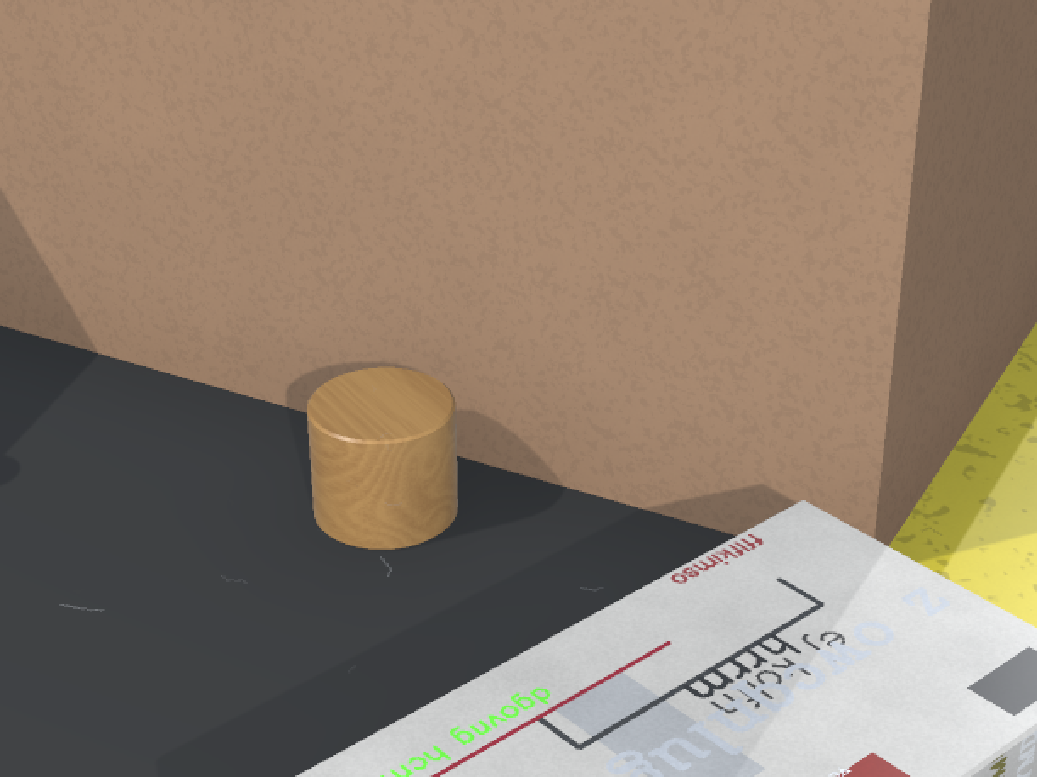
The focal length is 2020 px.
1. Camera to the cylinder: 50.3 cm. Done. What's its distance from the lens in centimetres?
It's 50.3 cm away.
